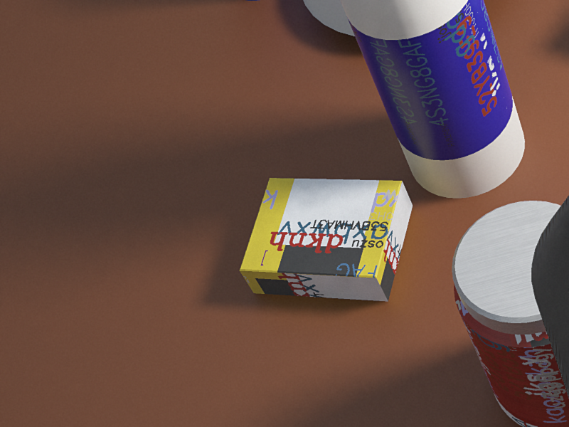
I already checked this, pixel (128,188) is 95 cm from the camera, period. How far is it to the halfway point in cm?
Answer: 47.5
